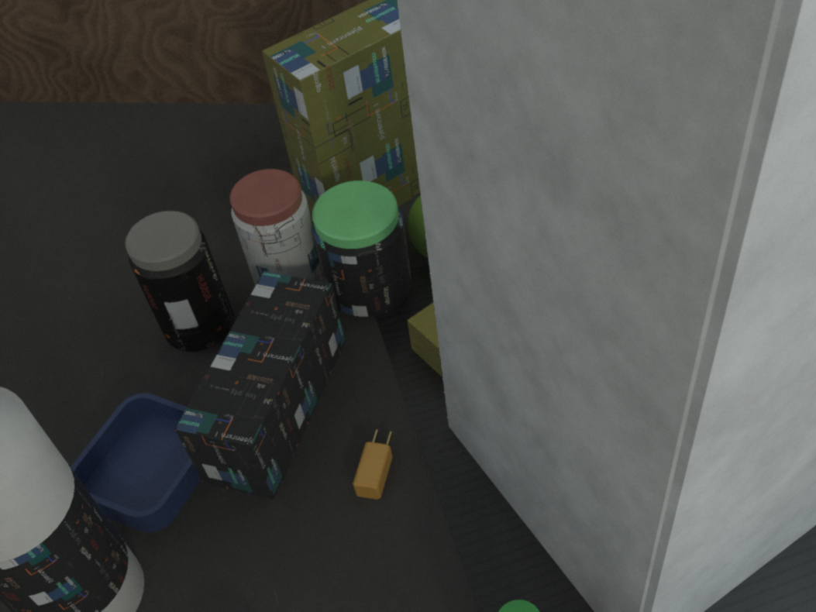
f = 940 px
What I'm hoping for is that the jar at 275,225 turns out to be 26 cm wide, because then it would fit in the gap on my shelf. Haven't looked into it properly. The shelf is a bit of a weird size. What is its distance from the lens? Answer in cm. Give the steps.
Physical span ≈ 6.7 cm
Edge pixels: (238, 237), (311, 222)
Span in the image = √((311 - 238)² + (237 - 222)²) = 75 px
Distance = focal length · physical span / span in the image = 940 · 6.7 / 75 = 84.0 cm
